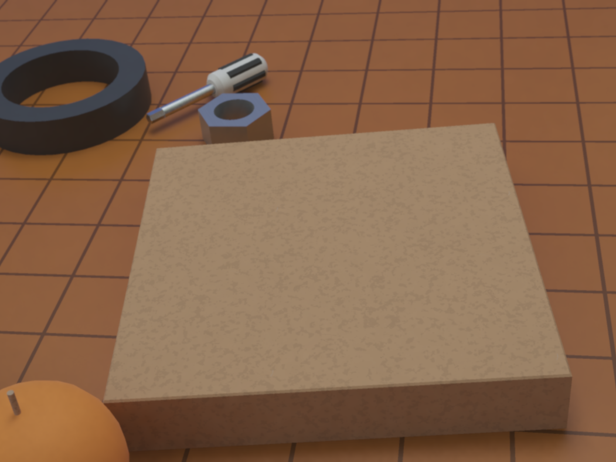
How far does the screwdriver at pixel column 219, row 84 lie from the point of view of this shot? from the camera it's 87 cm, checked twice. 87 cm
